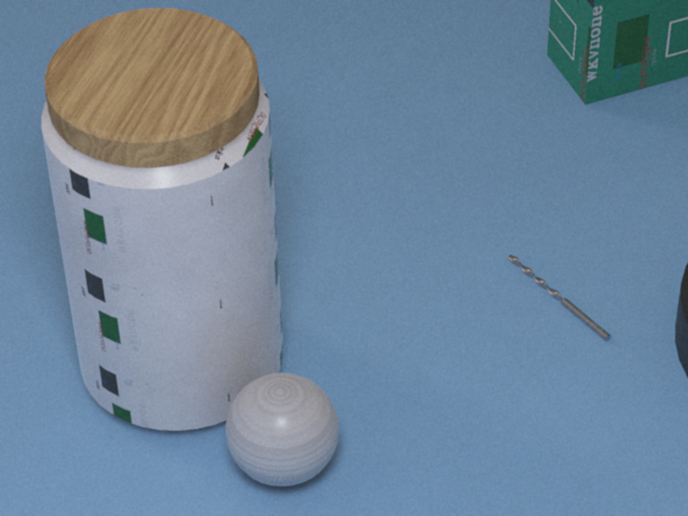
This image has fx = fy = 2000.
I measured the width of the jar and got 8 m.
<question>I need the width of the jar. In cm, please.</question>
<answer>It looks closer to 8 cm, so I'd double-check that 8 m.</answer>
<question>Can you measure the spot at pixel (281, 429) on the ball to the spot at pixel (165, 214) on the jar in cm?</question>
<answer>9.5 cm</answer>
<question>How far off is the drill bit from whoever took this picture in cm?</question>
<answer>82.9 cm</answer>
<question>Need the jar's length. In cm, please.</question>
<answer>16.5 cm</answer>
